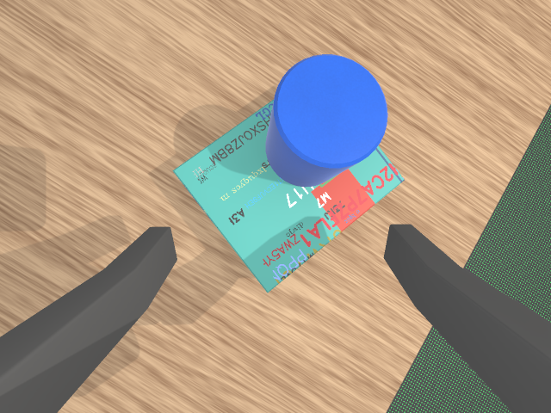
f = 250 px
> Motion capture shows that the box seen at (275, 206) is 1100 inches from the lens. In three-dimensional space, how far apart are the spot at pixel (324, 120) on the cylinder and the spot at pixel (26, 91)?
8.4 inches.
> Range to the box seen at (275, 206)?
I think there's been a mix-up: it looks like 5.8 inches, not 1100 inches.
